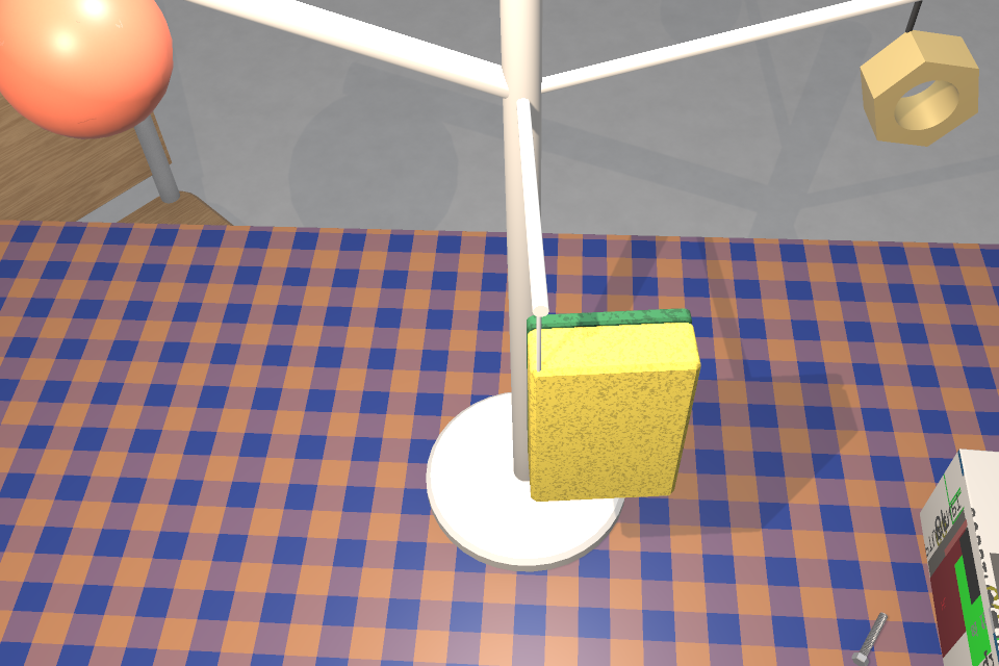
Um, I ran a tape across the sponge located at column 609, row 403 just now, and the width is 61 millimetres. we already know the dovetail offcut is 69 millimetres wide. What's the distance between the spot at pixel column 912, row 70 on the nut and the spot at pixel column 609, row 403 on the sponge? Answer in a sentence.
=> It comes to 168 millimetres.
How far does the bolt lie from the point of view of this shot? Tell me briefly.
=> 565 millimetres.
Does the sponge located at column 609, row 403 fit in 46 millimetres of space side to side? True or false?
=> false
